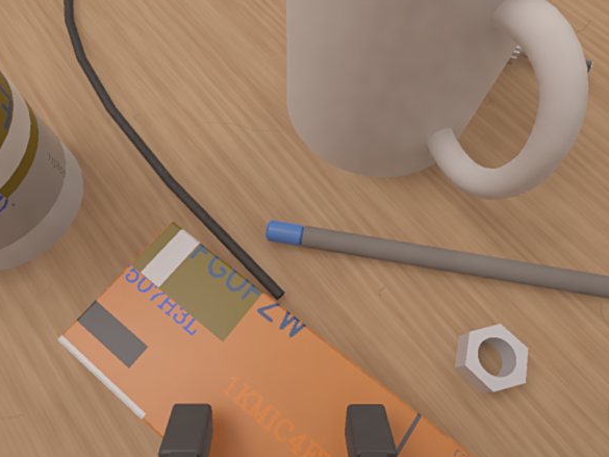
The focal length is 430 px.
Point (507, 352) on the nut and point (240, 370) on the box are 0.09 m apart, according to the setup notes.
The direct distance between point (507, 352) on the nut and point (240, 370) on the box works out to 0.09 m.
